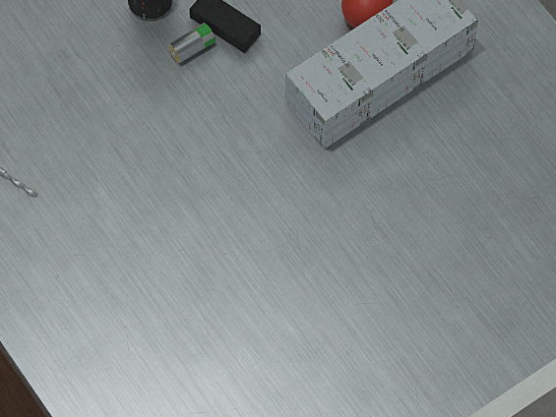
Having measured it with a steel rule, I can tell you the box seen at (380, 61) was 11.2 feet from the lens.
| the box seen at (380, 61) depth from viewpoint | 11.2 feet |
